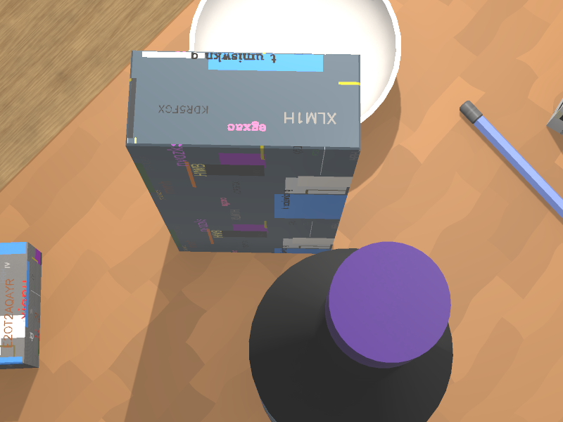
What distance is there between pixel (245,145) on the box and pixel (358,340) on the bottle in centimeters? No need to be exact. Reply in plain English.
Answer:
Roughly 14 cm.
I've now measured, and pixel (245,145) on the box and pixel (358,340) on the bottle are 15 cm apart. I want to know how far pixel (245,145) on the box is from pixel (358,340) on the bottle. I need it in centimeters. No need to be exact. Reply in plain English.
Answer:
The stated value is 15 cm.
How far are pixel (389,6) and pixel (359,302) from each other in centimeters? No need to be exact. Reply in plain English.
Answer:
Straight line: 37 cm.
